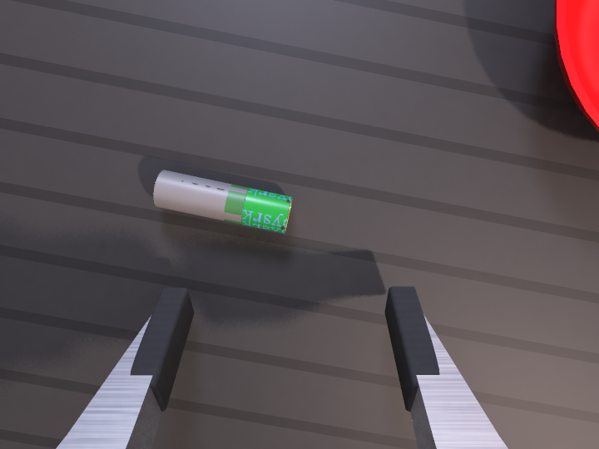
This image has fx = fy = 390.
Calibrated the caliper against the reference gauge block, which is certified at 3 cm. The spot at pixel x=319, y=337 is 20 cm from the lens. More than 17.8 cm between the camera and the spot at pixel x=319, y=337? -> Yes
